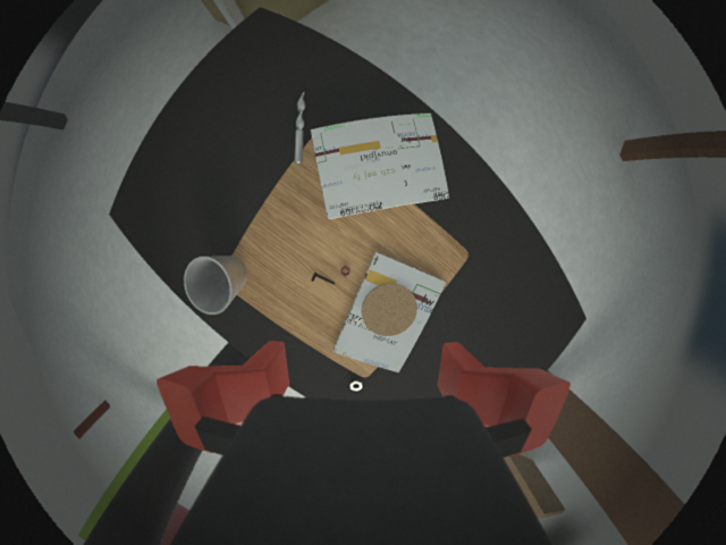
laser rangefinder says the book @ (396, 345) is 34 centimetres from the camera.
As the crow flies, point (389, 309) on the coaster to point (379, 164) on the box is 18.3 centimetres.
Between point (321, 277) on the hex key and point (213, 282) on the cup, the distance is 15.3 centimetres.
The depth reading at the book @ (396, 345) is 34 centimetres.
